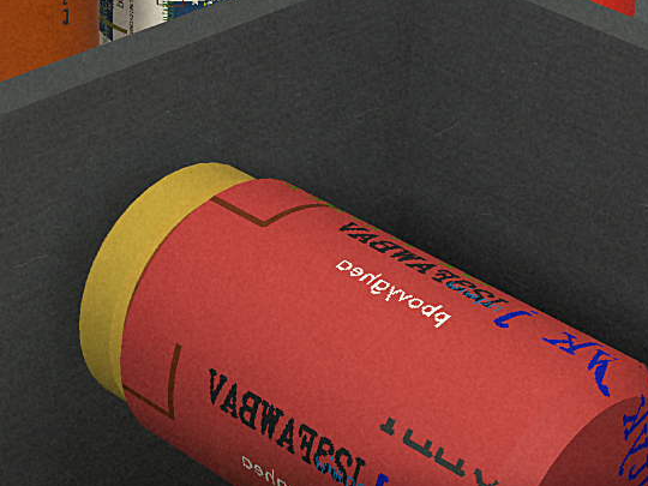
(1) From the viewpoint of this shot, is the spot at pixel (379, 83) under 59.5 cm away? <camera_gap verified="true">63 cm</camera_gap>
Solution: No
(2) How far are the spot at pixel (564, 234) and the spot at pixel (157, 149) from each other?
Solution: 13.7 cm
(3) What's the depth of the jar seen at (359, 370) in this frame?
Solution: 47.9 cm
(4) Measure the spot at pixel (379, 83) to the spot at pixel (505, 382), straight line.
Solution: 18.8 cm
